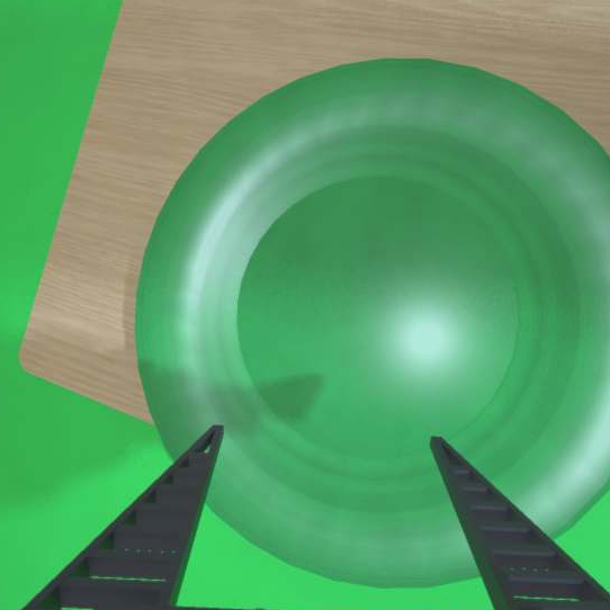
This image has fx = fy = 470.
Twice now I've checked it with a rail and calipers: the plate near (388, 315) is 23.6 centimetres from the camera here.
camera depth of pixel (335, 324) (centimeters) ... 24.3
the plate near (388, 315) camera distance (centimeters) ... 23.6
